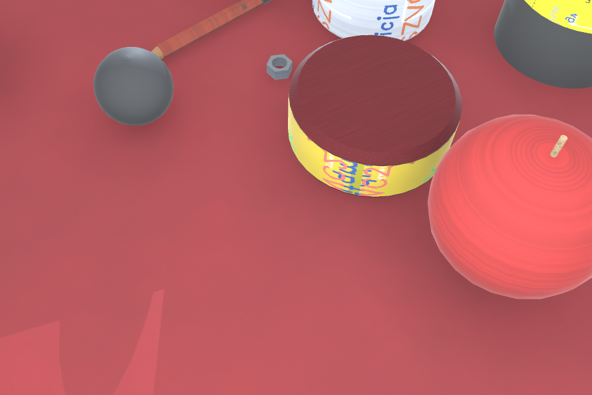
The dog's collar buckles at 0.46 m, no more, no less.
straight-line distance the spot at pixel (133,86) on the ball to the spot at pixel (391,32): 0.15 m.
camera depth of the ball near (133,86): 0.295 m.
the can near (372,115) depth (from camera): 0.287 m.
